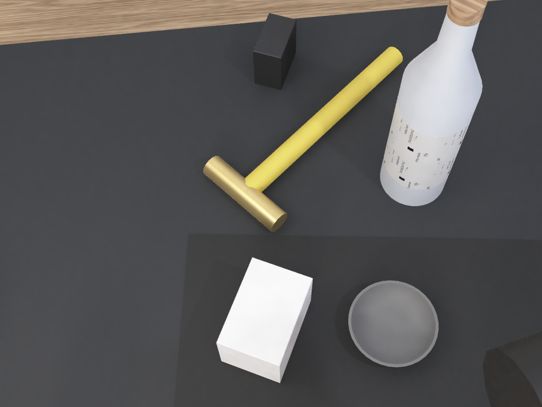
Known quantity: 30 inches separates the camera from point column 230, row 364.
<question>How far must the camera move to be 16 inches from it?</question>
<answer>14 inches</answer>
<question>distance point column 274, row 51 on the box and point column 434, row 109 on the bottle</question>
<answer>10 inches</answer>
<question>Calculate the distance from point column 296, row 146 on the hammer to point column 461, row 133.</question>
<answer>8 inches</answer>
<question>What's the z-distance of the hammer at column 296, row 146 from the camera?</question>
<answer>33.6 inches</answer>
